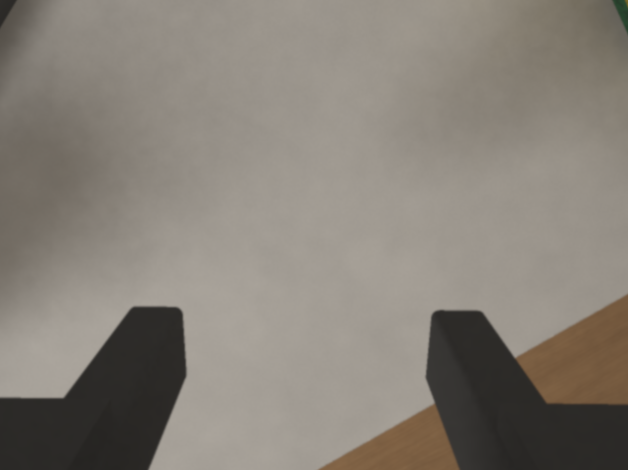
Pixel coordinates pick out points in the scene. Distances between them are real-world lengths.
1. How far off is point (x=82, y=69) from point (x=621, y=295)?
226 mm.
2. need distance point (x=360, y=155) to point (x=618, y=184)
100 mm.
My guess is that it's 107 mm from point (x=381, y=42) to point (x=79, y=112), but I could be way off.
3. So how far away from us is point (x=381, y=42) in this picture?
186 mm.
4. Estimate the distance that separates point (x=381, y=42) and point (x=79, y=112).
112 mm.
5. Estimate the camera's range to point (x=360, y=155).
197 mm.
